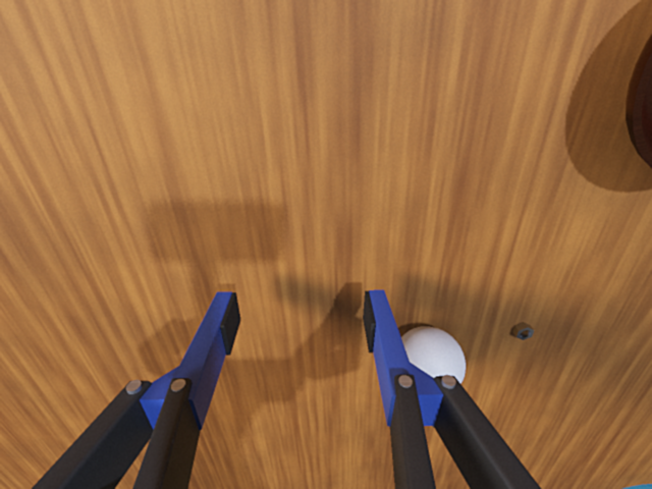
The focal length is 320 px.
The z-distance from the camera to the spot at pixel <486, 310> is 7.8 in.
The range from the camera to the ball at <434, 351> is 6.9 in.
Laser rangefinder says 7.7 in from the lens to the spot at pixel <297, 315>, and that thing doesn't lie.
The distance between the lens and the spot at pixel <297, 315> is 7.7 in.
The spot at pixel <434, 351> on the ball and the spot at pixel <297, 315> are 3.2 in apart.
